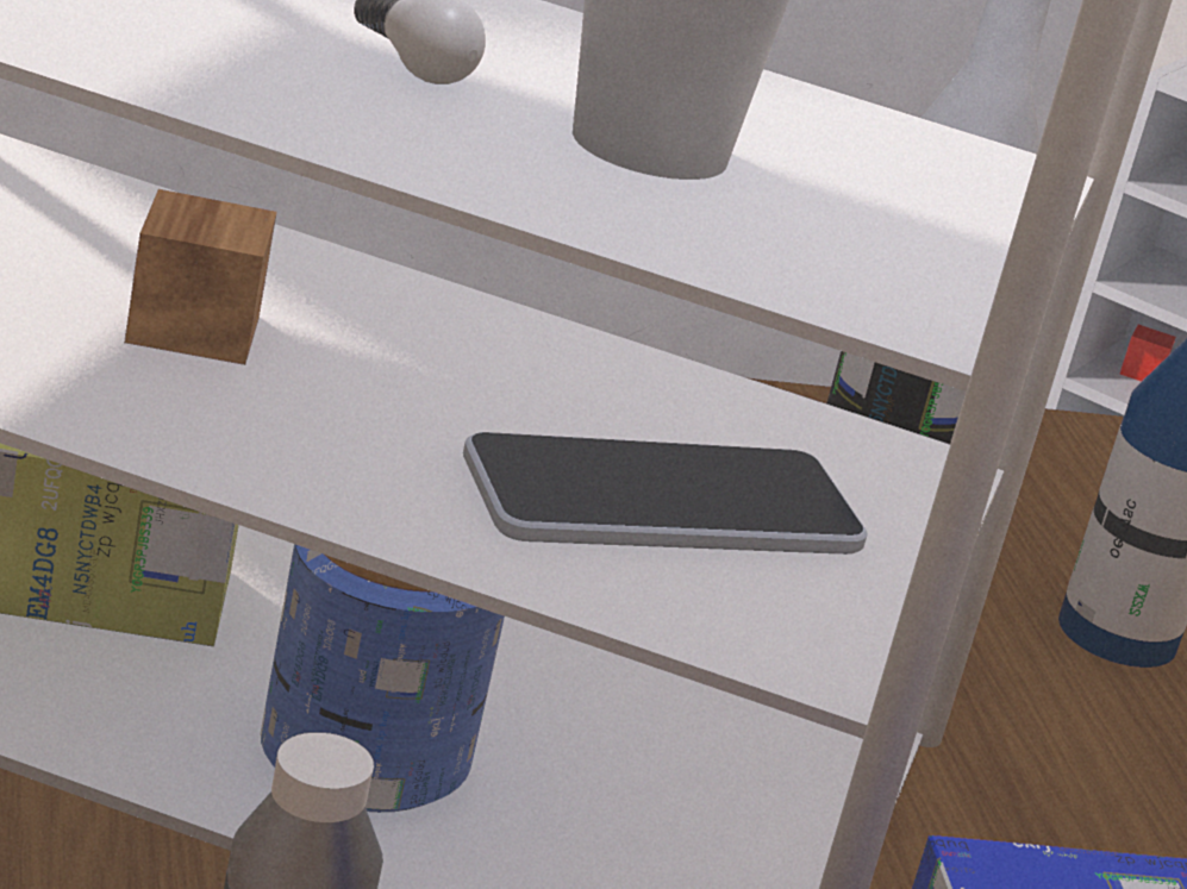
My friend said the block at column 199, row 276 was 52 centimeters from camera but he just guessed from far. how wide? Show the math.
Depth ~ 97.2 cm
Endpoints: (135, 264), (264, 288)
Apparent size = sqrt((264 - 135)**2 + (288 - 264)**2) = 131 px
Focal length ~ 2580 px
Actual size = depth * apparent size / focal length = 97.2 * 131 / 2580 = 4.9 cm
